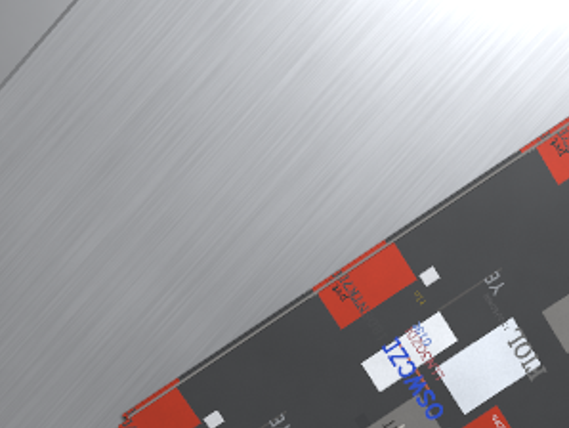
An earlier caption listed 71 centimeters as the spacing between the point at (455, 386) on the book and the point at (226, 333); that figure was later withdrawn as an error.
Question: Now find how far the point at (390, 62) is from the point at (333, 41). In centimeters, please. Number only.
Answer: 2.2

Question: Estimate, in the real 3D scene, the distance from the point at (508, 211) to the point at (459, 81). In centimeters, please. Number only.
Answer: 4.9

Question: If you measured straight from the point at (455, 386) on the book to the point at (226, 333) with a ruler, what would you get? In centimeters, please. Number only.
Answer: 8.3

